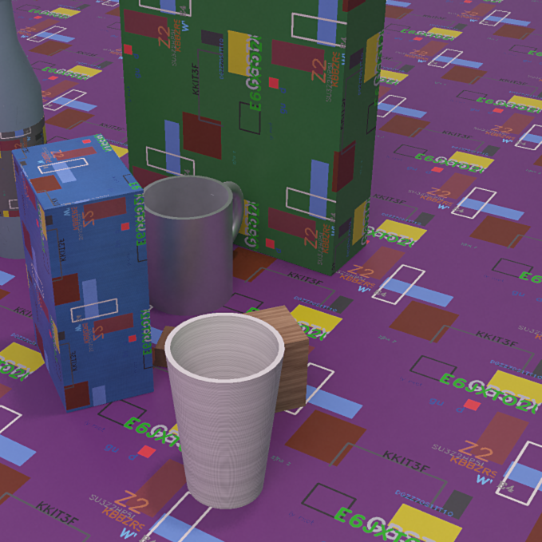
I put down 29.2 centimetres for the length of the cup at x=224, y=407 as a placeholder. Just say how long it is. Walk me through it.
Distance from the camera: about 63.1 cm
Opposite edges: (200, 502), (230, 313)
Size in the image = sqrt((230 - 200)^2 + (502 - 313)^2) = 191 px
Focal length: about 1060 px
Real size = distance from the camera * size in the image / focal length = 63.1 * 191 / 1060 = 11.4 cm
